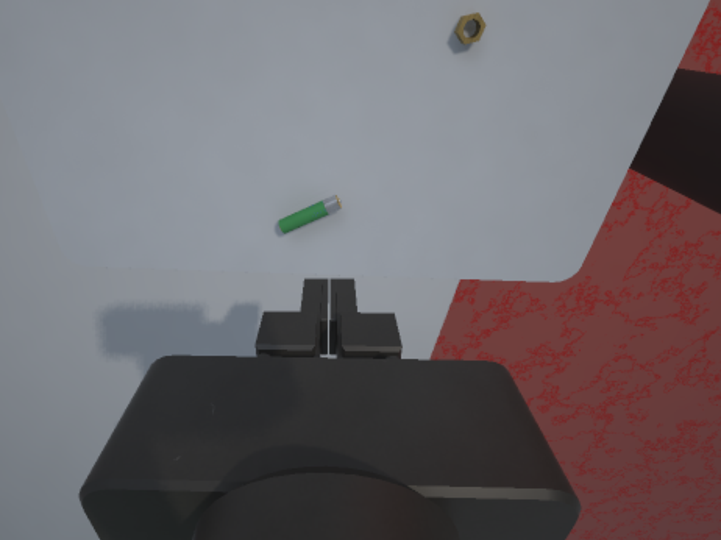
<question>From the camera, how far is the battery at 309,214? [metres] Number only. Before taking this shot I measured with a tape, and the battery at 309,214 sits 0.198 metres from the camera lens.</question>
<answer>0.198</answer>
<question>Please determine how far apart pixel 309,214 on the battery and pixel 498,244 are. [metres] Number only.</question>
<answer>0.109</answer>
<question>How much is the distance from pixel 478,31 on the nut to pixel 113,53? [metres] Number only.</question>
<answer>0.156</answer>
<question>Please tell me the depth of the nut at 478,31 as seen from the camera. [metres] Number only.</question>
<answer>0.163</answer>
